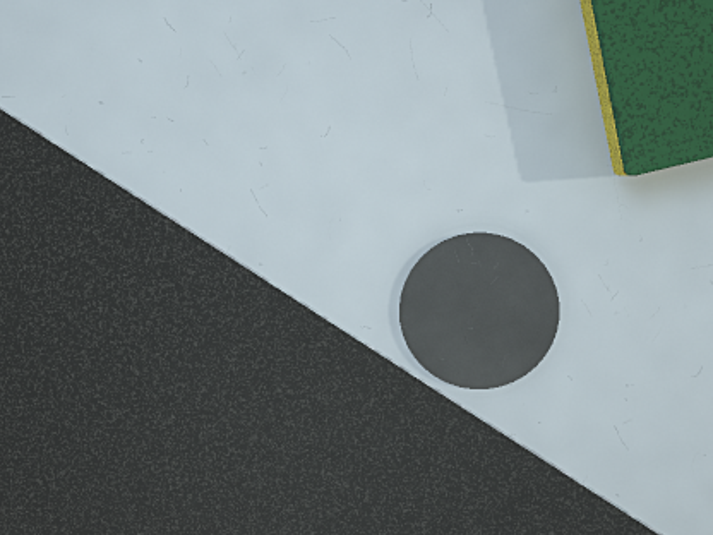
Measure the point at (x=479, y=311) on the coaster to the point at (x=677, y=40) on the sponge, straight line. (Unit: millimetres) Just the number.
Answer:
161
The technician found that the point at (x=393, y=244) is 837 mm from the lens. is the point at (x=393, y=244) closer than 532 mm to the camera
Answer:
no
